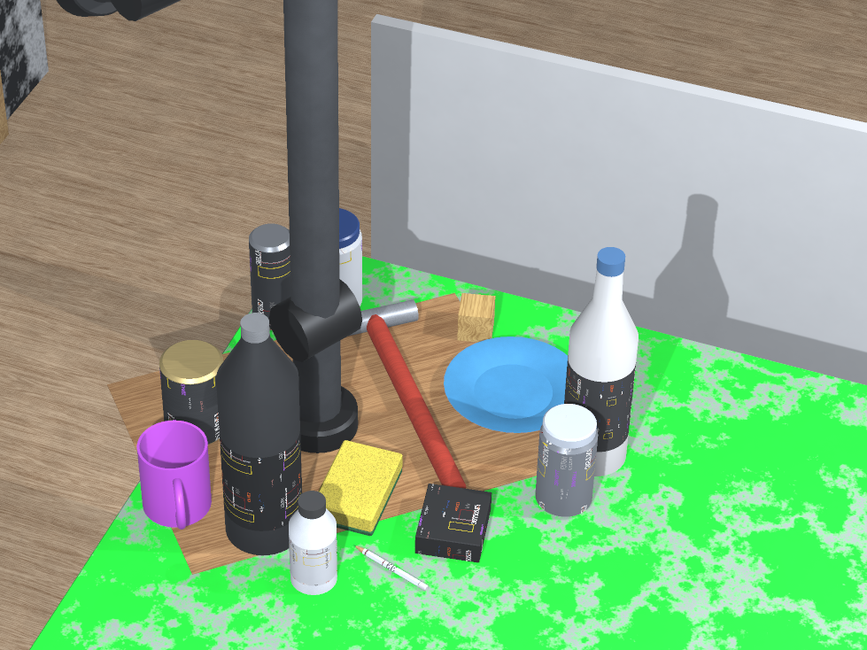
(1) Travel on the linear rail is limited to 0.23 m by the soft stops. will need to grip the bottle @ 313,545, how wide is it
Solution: 0.05 m.
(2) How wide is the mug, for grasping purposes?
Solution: 0.08 m.
